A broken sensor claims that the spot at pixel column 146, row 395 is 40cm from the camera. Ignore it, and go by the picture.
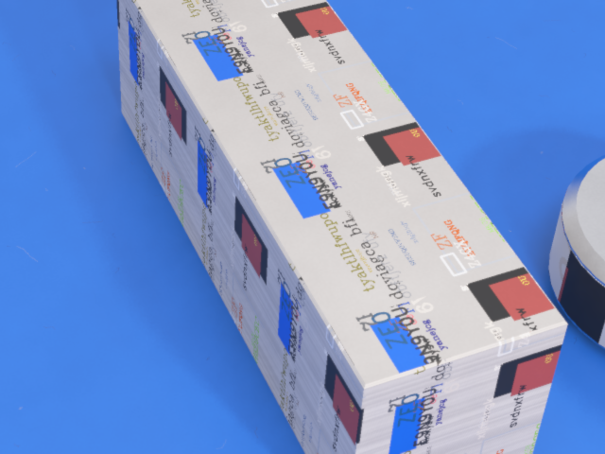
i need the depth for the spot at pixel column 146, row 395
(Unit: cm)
47.2
